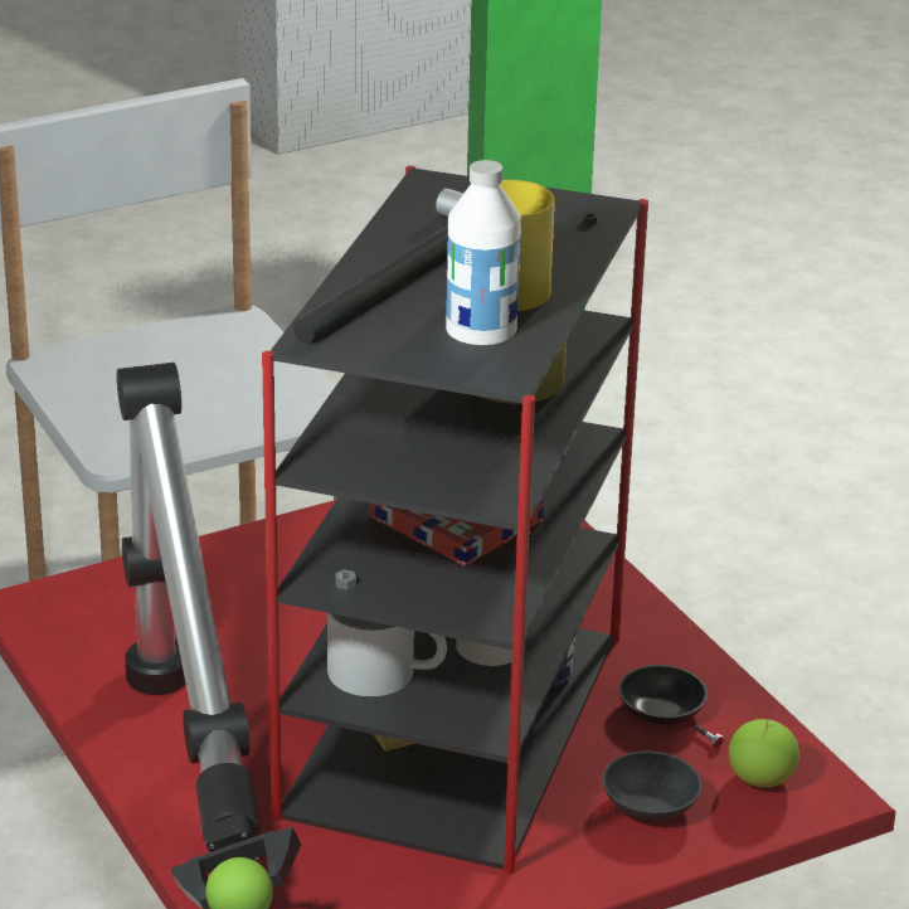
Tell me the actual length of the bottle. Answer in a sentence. The true length of the bottle, not its pixel size, is 0.18 m.
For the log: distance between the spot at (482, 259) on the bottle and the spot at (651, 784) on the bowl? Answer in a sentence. The straight-line distance between the spot at (482, 259) on the bottle and the spot at (651, 784) on the bowl is 0.67 m.
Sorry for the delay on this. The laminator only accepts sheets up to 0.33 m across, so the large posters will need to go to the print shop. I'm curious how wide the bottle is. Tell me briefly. Width-wise, the bottle comes in at 0.07 m.
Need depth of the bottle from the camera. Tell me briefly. The bottle is at a depth of 2.41 m.
